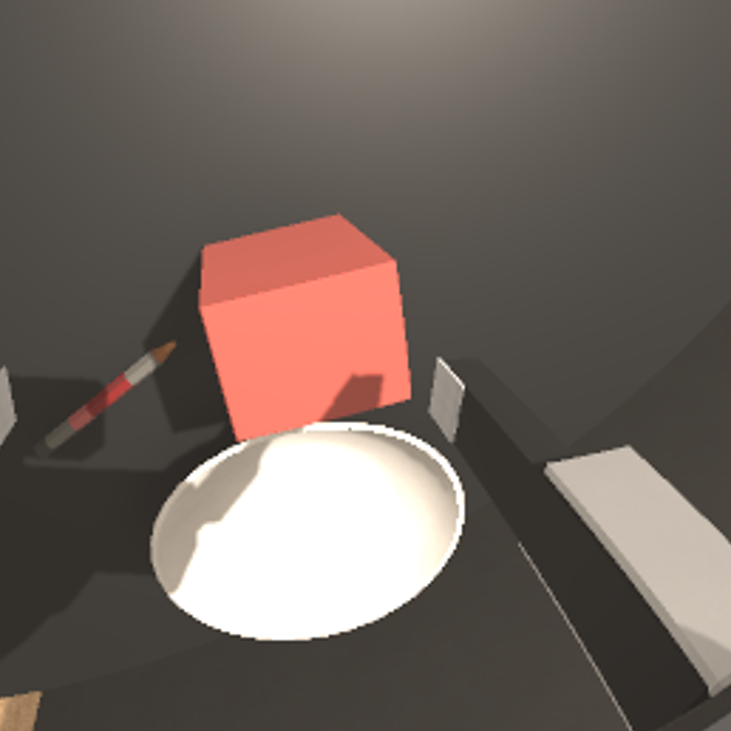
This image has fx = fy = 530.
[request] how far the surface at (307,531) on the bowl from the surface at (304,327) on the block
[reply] 170 mm
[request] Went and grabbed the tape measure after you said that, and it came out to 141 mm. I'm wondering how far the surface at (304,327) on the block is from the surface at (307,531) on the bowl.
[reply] 141 mm
